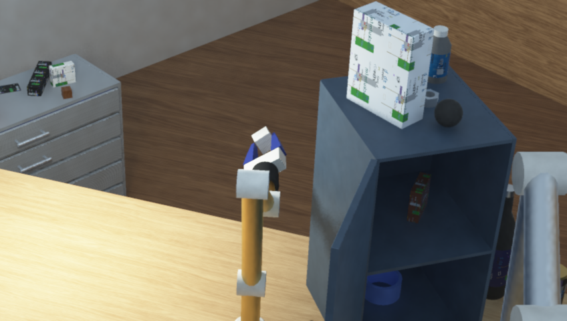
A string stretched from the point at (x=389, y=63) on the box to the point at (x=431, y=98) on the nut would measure 0.16 meters.
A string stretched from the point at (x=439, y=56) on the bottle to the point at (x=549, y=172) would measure 0.36 meters.
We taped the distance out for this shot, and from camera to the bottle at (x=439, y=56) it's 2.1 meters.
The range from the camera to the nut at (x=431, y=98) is 2.05 meters.
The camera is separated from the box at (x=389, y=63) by 1.95 meters.
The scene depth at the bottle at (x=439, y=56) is 2.1 meters.
